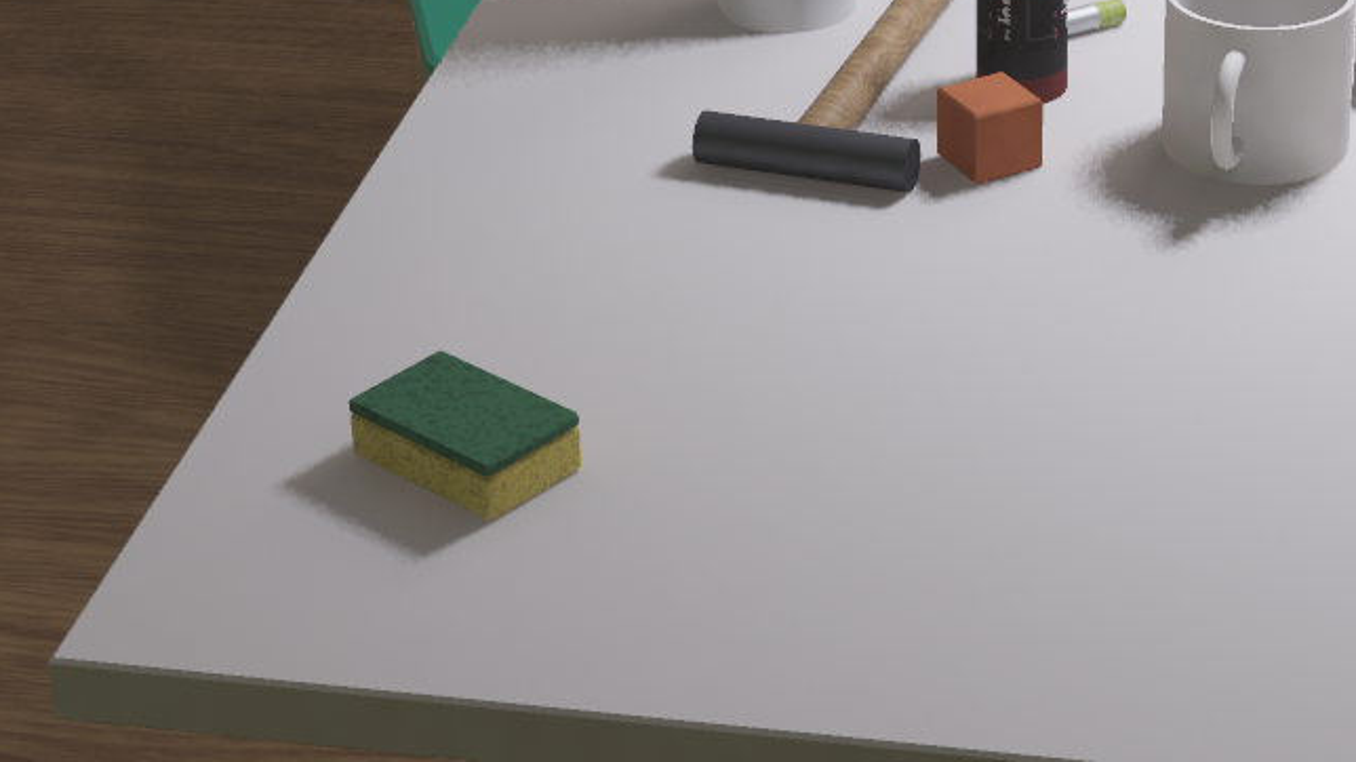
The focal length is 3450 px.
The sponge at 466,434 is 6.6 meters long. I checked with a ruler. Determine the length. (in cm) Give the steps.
6.6 meters can't be right, so I'll go by the picture.
Distance from the camera ~ 146.7 cm
Endpoints: (373, 387), (560, 479)
Span in the image = sqrt((560 - 373)**2 + (479 - 387)**2) = 208 px
True span = distance from the camera * span in the image / focal length = 146.7 * 208 / 3450 = 8.8 cm
